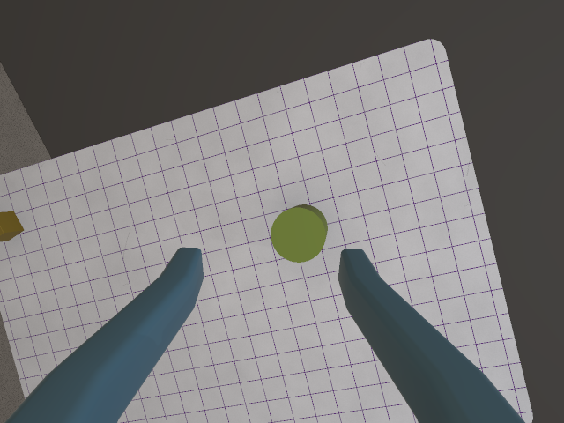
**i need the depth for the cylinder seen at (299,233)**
0.224 m

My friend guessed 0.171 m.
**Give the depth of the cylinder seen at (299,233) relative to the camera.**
0.224 m

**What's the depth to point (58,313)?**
0.305 m

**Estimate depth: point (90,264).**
0.296 m

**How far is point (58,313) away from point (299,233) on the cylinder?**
0.237 m

